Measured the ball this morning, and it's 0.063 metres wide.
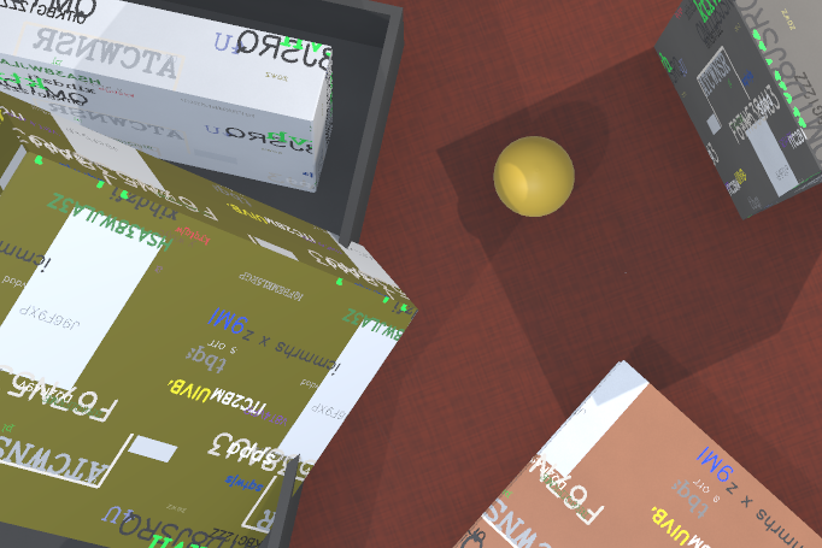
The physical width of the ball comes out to 0.063 metres.
